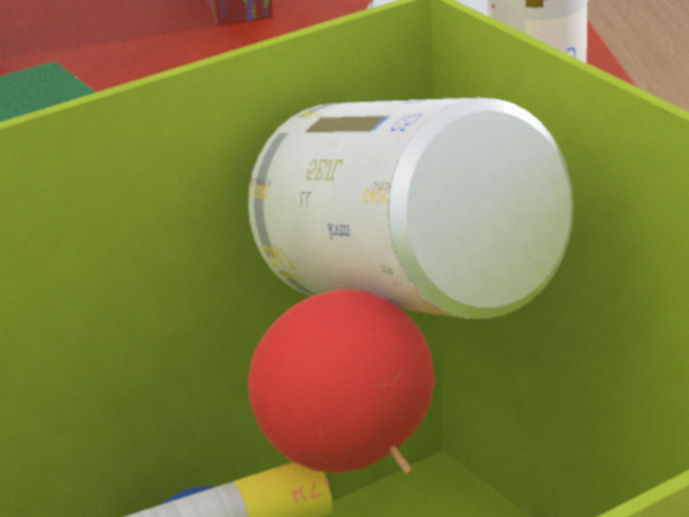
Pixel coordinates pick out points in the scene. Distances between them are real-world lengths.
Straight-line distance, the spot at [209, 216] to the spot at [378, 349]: 4.9 inches.
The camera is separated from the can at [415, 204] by 25.4 inches.
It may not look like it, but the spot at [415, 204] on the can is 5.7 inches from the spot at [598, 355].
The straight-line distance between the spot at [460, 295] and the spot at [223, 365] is 6.3 inches.
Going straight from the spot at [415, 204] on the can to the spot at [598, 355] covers 5.7 inches.
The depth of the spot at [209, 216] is 29.8 inches.
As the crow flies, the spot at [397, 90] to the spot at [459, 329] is 4.5 inches.
